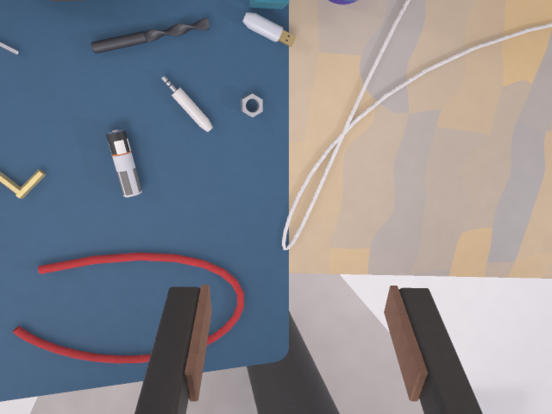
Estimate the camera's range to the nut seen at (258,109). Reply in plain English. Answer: I'd say 338 millimetres.
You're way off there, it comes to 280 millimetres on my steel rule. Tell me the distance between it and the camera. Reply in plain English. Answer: That's given as 280 millimetres.
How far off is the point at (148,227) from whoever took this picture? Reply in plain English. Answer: The depth is 291 millimetres.
